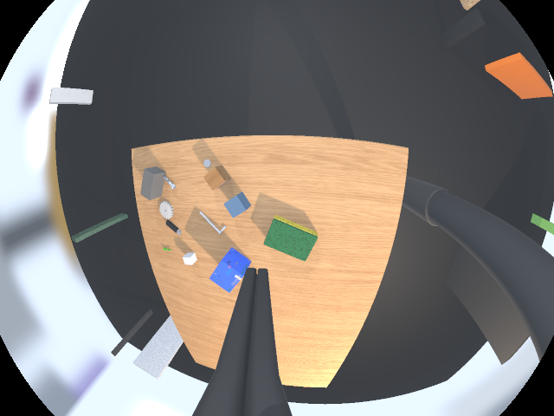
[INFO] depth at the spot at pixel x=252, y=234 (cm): 43
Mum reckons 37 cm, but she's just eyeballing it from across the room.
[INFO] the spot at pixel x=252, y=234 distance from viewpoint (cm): 43
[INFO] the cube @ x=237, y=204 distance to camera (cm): 38
